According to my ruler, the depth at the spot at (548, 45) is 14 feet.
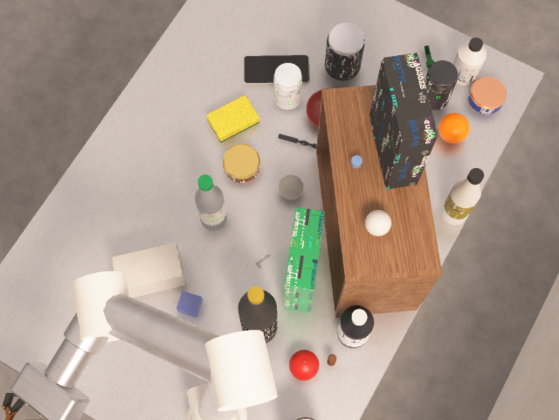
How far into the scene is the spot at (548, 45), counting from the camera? 14 feet
